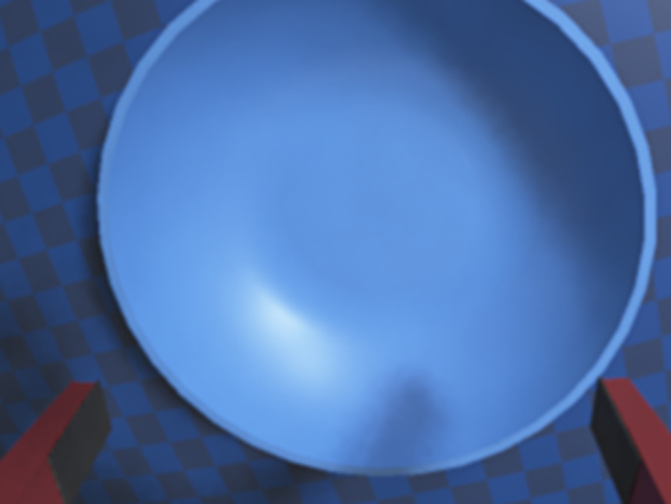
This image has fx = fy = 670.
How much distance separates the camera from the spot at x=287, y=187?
20 cm
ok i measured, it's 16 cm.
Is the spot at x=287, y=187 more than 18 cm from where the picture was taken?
no
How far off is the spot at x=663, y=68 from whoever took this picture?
14 cm
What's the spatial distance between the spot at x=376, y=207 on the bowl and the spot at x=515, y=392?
5 cm
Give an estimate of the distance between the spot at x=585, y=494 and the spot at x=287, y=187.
13 cm
